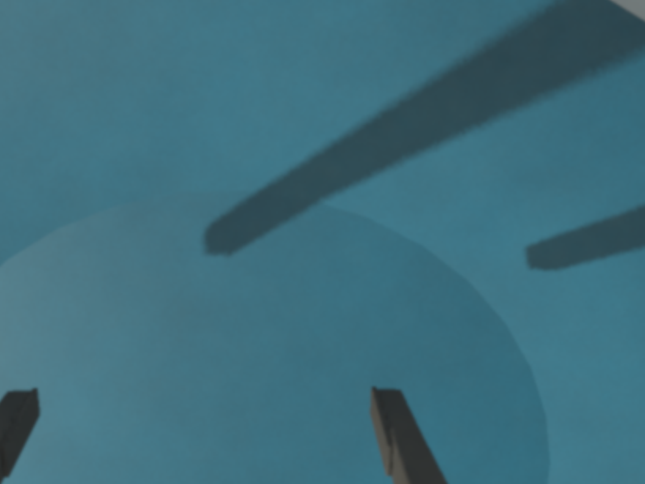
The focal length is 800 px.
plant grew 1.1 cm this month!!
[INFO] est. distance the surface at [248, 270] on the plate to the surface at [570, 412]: 7.9 cm
